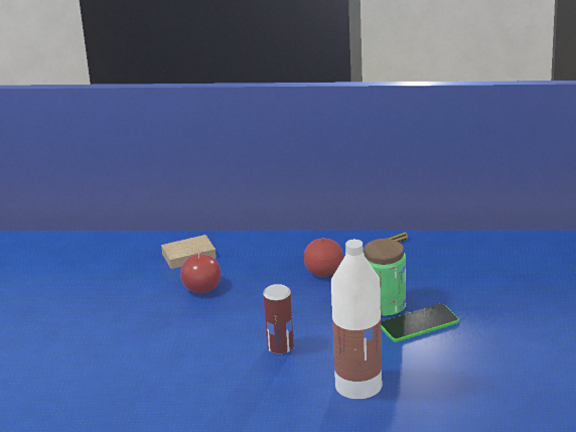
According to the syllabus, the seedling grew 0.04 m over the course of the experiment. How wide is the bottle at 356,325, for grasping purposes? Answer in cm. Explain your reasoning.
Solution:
Distance: about 261.0 cm
Endpoints: (333, 319), (380, 318)
Apparent size = sqrt((380 - 333)^2 + (319 - 318)^2) = 47 px
Focal length: about 1440 px
Actual size = distance * apparent size / focal length = 261.0 * 47 / 1440 = 8.5 cm
